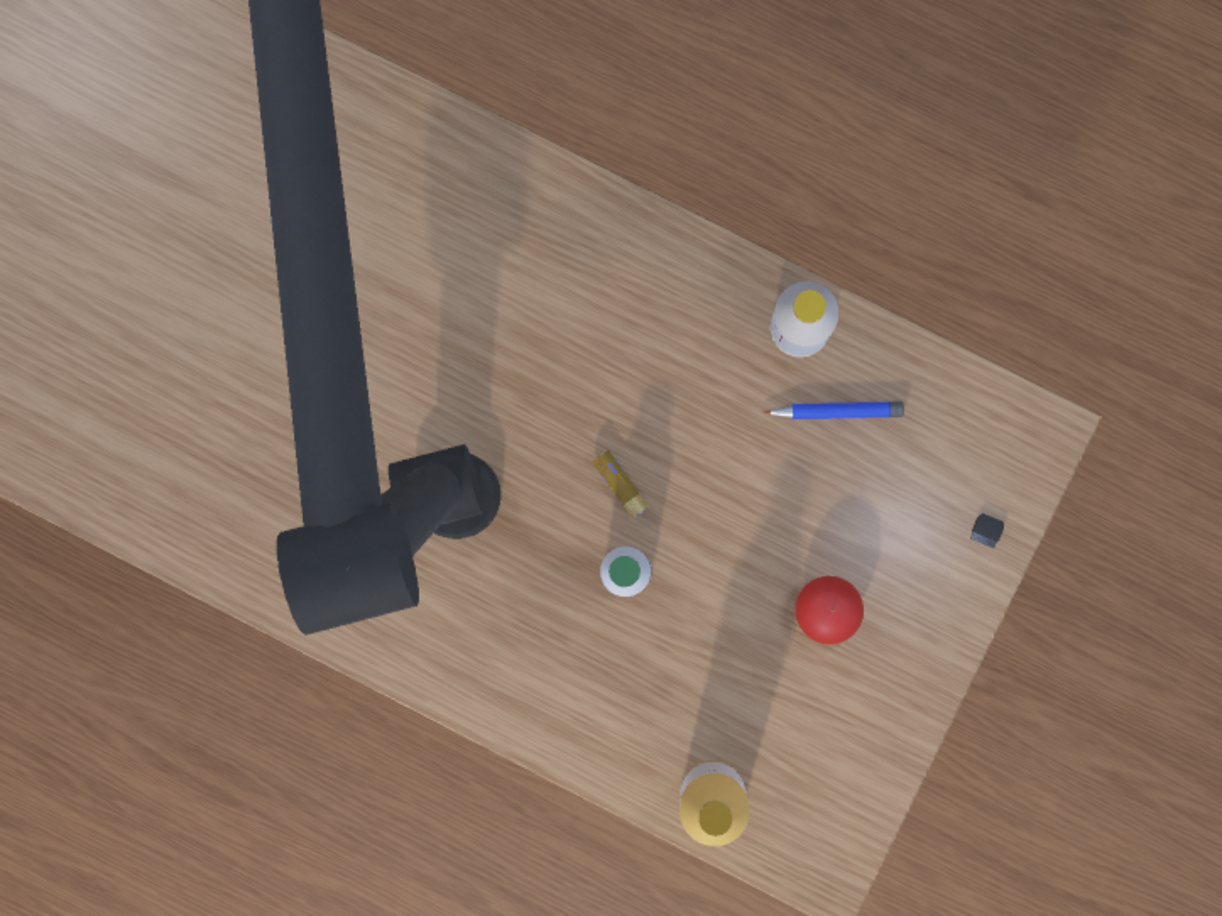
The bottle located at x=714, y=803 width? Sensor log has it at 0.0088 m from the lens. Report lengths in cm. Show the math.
0.0088 m can't be right, so I'll go by the picture.
Distance from the camera ≈ 168.4 cm
Endpoints: (680, 803), (747, 803)
Size in the image = 747 - 680 = 67 px
Focal length ≈ 1840 px
Real size = distance from the camera × size in the image / focal length = 168.4 × 67 / 1840 = 6.1 cm
